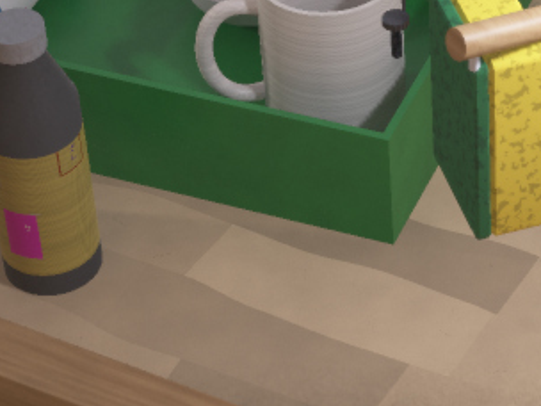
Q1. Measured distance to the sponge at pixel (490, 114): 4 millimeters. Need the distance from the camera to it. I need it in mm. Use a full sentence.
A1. About 967 millimeters, going by the photo. Is 4 millimeters a typo?

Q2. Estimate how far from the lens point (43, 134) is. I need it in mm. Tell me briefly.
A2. Maybe 1318 millimeters.

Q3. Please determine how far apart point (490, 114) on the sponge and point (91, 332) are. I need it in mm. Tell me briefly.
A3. Straight line: 451 millimeters.

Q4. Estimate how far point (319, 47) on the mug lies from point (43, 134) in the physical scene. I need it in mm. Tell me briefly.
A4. Looks like 171 millimeters.

